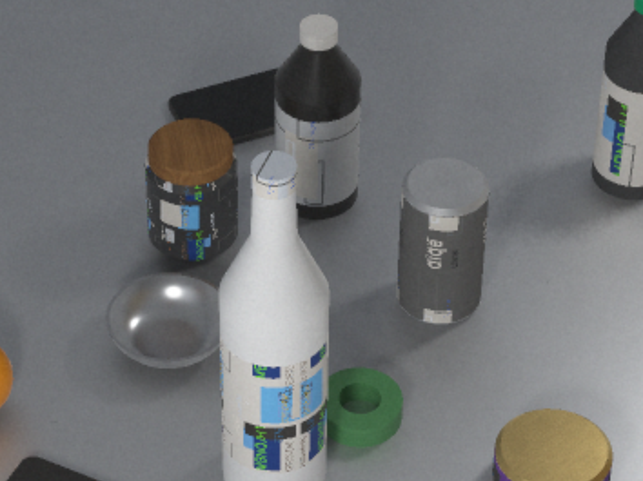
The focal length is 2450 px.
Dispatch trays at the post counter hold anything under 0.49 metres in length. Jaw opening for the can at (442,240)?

Approximately 0.06 metres

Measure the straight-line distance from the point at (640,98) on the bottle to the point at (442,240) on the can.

Approximately 0.22 metres

